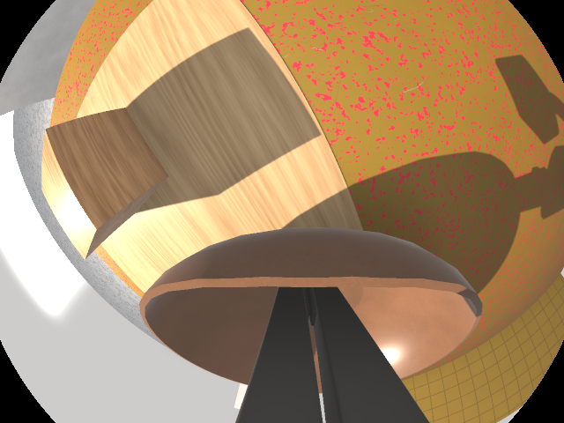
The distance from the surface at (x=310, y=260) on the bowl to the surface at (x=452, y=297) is 0.09 m.
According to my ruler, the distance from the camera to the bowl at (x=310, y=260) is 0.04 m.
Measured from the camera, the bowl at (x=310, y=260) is 0.04 m away.
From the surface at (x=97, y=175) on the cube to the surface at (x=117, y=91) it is 0.07 m.
